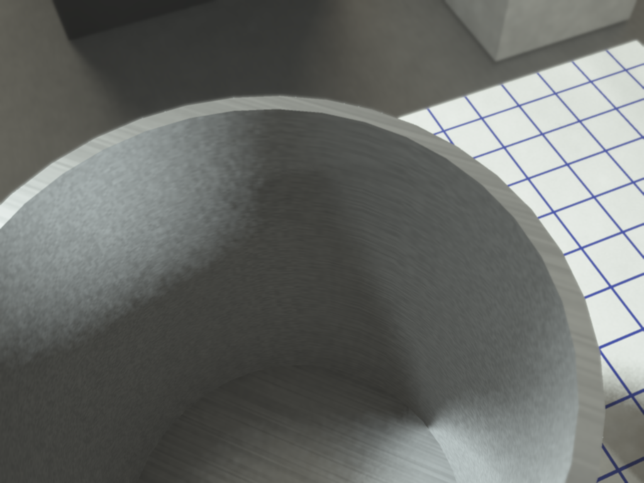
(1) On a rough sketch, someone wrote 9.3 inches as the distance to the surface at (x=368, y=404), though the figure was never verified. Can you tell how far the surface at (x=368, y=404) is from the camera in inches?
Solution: 7.2 inches
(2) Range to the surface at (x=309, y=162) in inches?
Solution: 4.7 inches
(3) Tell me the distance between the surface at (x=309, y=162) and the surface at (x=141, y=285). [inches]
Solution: 1.7 inches
